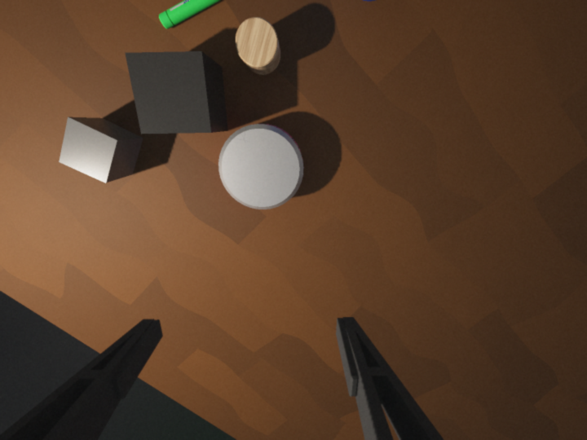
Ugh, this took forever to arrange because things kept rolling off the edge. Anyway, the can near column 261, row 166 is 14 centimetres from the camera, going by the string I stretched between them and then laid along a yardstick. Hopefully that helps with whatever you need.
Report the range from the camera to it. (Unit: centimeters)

14 centimetres

